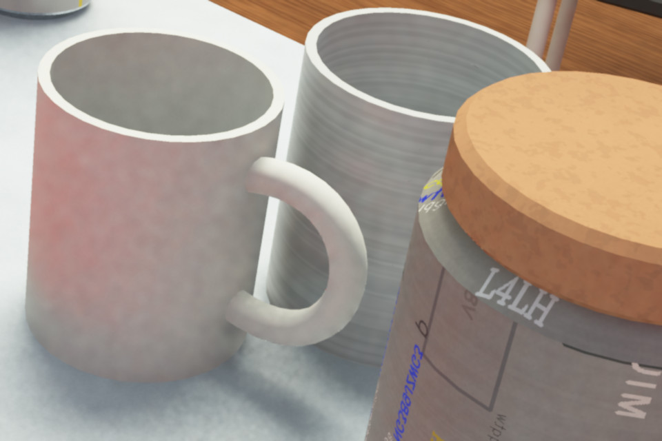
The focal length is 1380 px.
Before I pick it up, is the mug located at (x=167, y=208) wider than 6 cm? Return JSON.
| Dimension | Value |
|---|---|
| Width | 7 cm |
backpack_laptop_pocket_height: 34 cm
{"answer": true}
